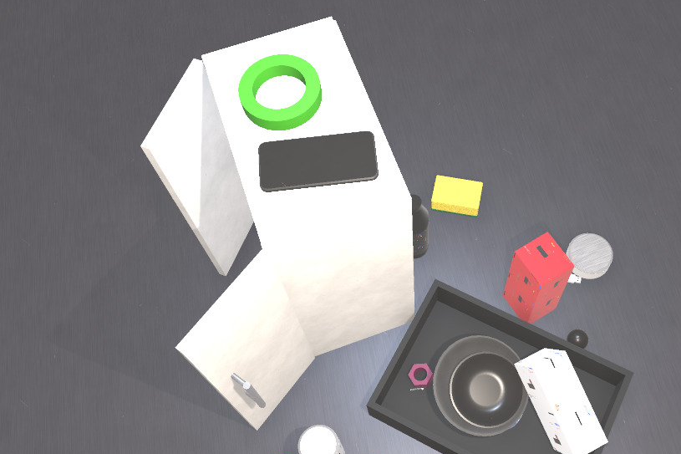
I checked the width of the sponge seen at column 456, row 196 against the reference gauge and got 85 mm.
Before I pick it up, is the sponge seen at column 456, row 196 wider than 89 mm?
Nope.
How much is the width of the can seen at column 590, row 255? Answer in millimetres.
About 76 mm.
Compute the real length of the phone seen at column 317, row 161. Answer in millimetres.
About 145 mm.
